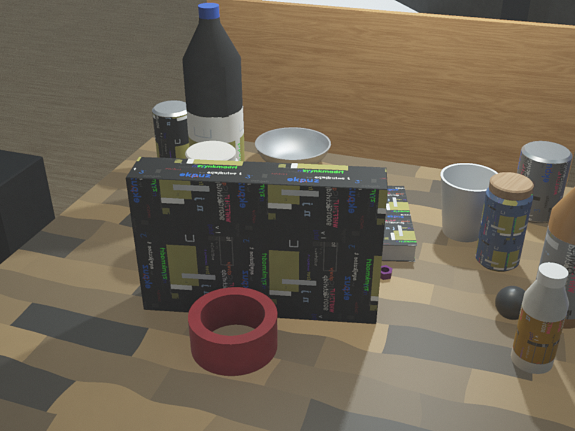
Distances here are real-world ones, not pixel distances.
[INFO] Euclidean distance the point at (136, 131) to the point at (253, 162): 2.718 m
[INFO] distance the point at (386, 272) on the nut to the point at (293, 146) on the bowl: 0.417 m
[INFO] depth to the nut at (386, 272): 0.941 m
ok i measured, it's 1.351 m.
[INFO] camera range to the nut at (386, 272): 1.351 m
